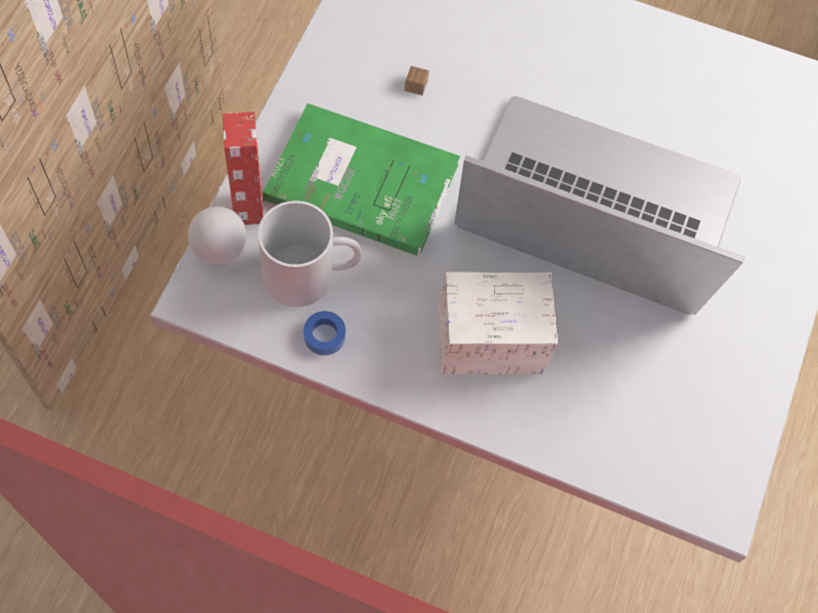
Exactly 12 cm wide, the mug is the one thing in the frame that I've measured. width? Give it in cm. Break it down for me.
True size ≈ 12.0 cm (from the question)
No estimate is needed, so the answer is 12.0 cm.
